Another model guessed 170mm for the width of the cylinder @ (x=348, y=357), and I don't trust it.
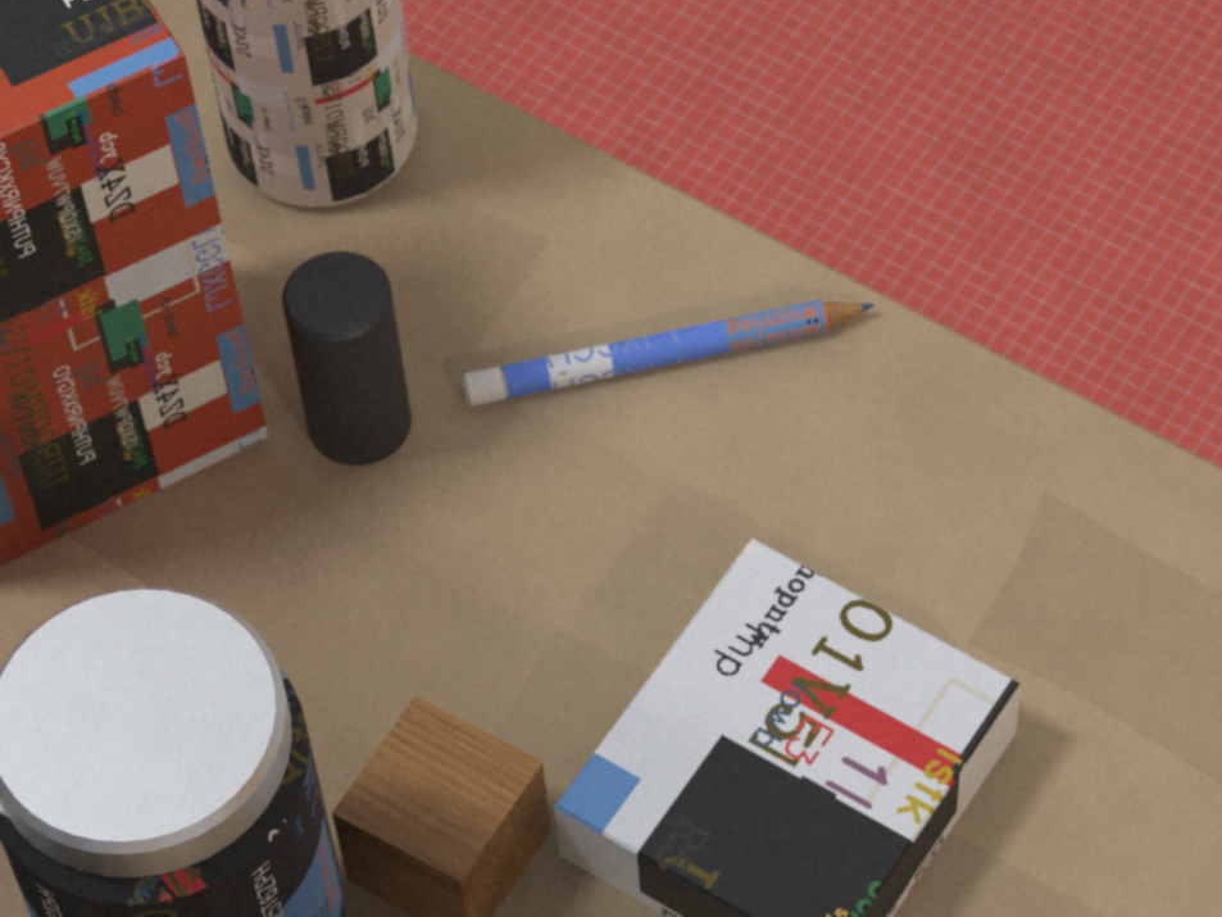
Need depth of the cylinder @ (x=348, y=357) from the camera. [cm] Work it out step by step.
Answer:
Real span ≈ 2.7 cm
Opposite edges: (295, 367), (400, 349)
Span in the image = √((400 - 295)² + (367 - 349)²) = 107 px
Focal length ≈ 3830 px
Depth = focal length × real span / span in the image = 3830 × 2.7 / 107 = 96.6 cm
